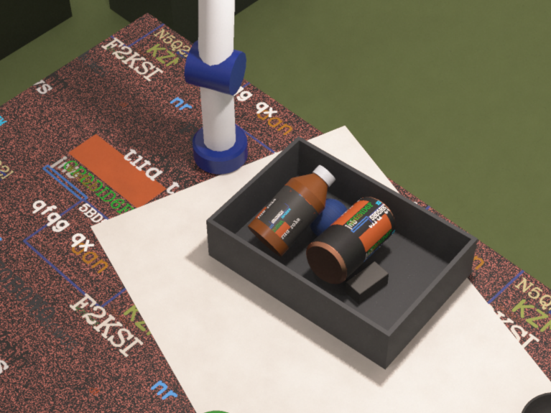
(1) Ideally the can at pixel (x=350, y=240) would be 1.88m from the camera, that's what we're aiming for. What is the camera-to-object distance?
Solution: I'd estimate 1.58m.
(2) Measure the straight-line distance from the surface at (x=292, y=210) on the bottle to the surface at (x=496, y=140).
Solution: Looks like 1.46m.
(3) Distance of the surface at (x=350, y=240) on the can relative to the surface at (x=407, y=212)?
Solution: Just about 0.12m.
